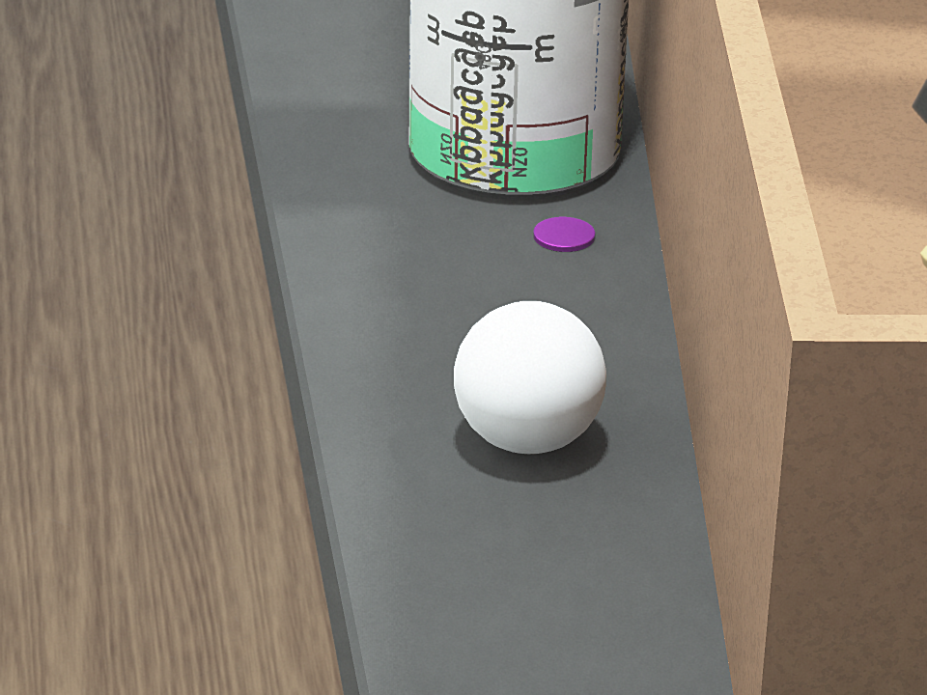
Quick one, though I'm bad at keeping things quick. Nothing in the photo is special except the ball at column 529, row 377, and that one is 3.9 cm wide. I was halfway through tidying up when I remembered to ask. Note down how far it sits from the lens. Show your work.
Physical span ~ 3.9 cm (given)
Edge pixels: (454, 377), (605, 377)
Span in pixels = 605 - 454 = 151 px
Focal length ~ 2880 px
Distance = focal length * physical span / span in pixels = 2880 * 3.9 / 151 = 74.4 cm
